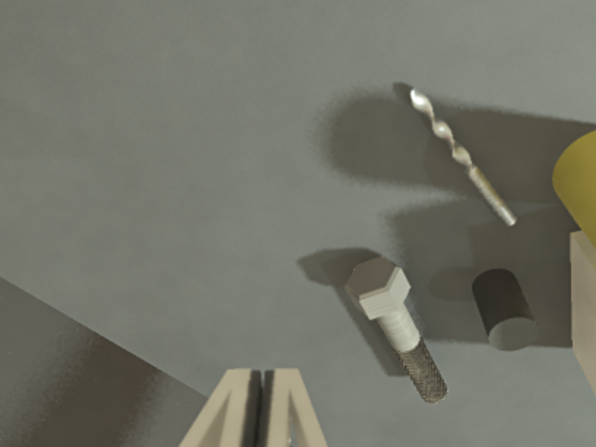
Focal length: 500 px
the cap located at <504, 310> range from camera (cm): 16.7
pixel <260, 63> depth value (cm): 14.4
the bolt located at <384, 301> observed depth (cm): 17
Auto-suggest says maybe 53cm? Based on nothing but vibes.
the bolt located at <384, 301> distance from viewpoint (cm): 17
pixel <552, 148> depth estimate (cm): 15.5
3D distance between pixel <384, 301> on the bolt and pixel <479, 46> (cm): 8.4
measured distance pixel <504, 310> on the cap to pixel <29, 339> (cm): 51.9
